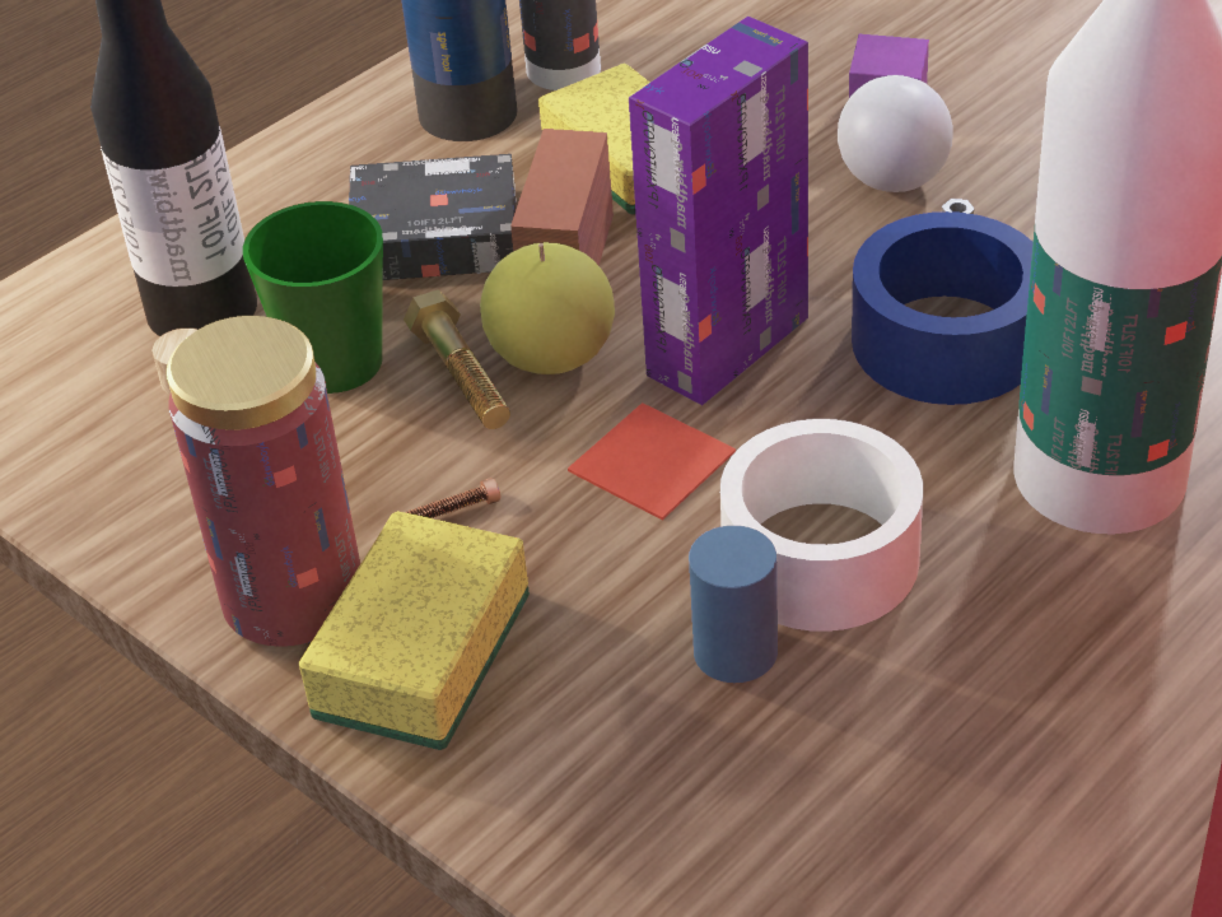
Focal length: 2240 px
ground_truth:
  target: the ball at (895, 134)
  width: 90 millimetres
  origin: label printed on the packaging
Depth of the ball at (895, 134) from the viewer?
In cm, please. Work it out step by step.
Physical size ≈ 9.0 cm (from the question)
Edges: (838, 133), (952, 133)
Apparent size = 952 − 838 = 114 px
Depth = focal length × physical size ÷ apparent size = 2240 × 9.0 ÷ 114 = 176.8 cm
